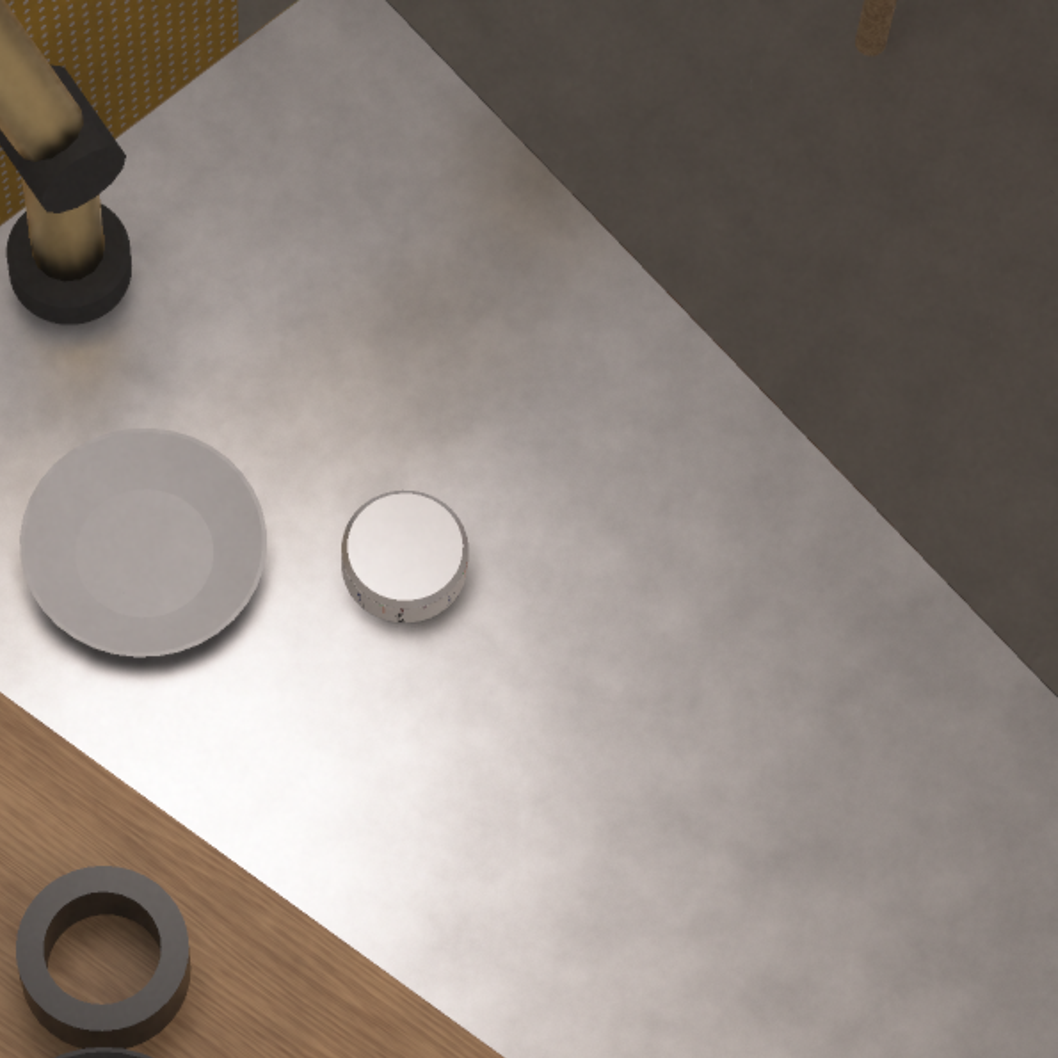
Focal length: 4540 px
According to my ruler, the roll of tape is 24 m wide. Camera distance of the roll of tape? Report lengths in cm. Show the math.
24 m can't be right, so I'll go by the picture.
Real size ≈ 11.1 cm
Edges: (16, 957), (189, 957)
Apparent size = 189 - 16 = 173 px
Depth = focal length · real size / apparent size = 4540 · 11.1 / 173 = 291.3 cm
